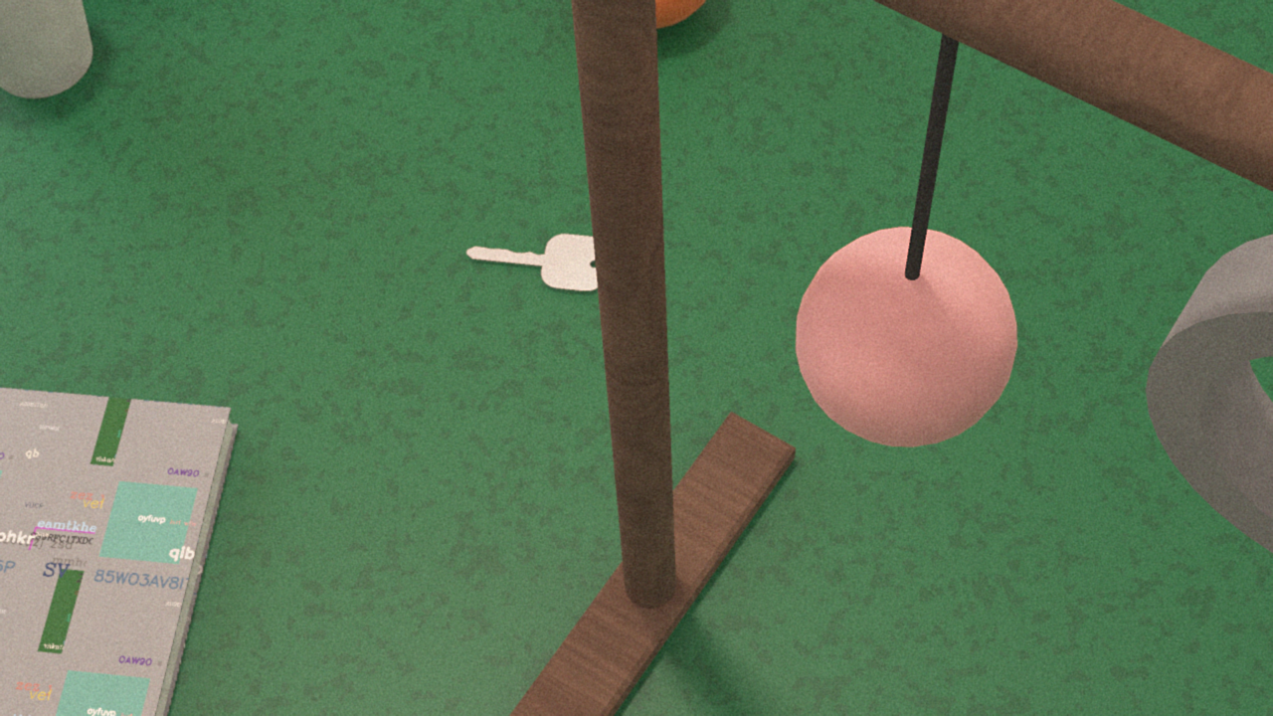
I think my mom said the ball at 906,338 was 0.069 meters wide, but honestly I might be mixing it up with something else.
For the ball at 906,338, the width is 0.054 meters.
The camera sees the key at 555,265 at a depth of 0.837 meters.
